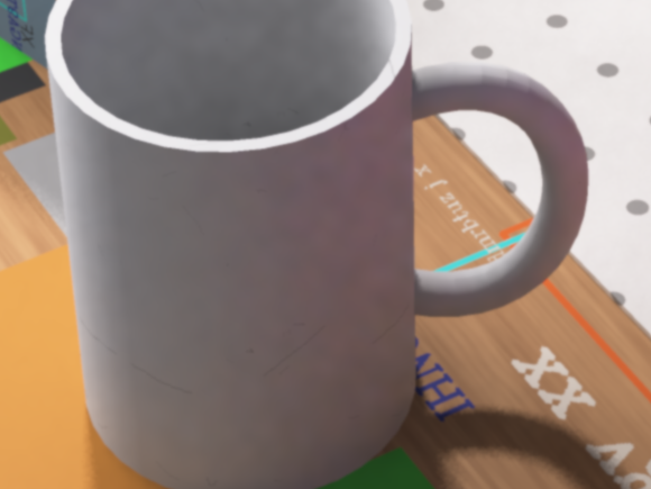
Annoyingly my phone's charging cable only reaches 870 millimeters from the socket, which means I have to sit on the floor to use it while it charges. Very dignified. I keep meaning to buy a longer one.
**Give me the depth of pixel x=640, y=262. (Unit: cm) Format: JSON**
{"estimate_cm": 71.8}

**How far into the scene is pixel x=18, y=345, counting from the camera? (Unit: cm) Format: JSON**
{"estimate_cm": 70.7}

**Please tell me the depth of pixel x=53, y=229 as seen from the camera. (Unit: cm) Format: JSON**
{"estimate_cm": 73.4}

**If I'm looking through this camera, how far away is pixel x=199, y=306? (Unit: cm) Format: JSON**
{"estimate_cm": 63.2}

